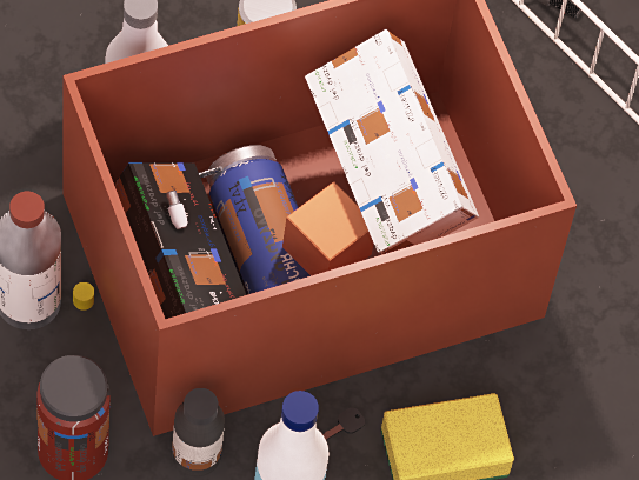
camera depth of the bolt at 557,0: 3.28 m.
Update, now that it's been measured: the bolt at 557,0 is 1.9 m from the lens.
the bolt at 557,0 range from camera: 1.9 m.
